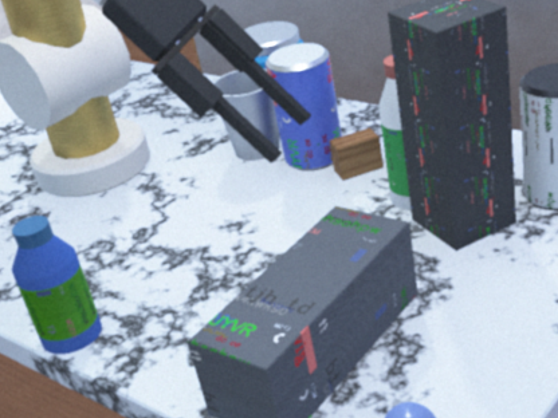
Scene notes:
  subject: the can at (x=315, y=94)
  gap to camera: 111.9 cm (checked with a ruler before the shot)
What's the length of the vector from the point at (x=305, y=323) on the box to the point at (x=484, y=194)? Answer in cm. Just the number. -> 28.8
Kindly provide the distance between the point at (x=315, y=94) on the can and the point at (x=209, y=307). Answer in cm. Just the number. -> 30.9
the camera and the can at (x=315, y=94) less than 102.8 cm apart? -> no
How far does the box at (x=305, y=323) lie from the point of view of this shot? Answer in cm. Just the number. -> 76.9
